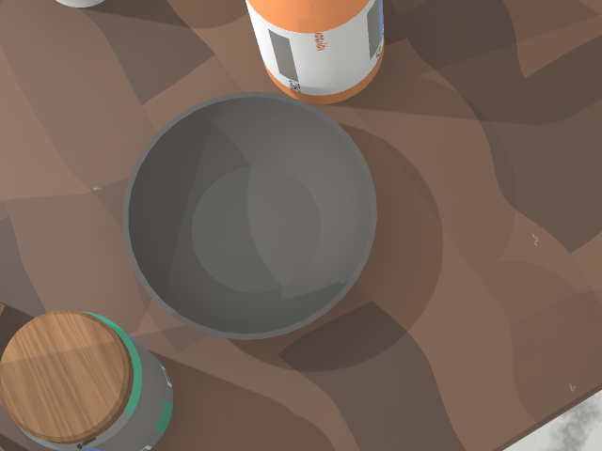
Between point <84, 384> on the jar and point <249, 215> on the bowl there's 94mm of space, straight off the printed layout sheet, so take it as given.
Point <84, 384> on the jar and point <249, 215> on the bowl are 94mm apart.
